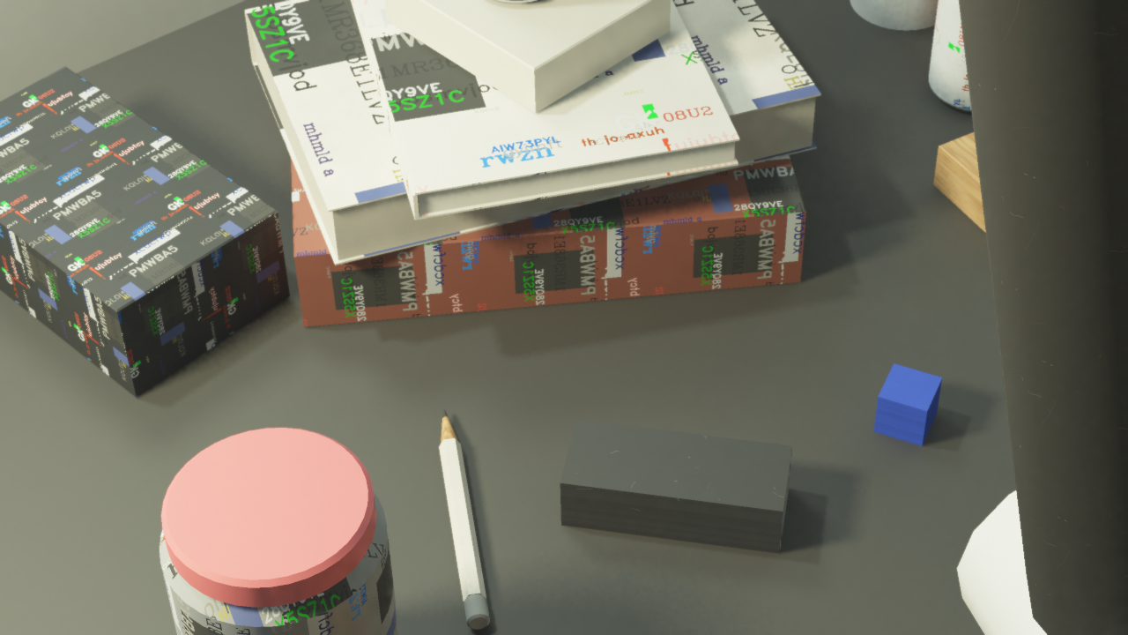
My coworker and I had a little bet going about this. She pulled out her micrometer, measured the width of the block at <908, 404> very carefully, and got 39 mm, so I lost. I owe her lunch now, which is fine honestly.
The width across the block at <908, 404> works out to 39 mm.
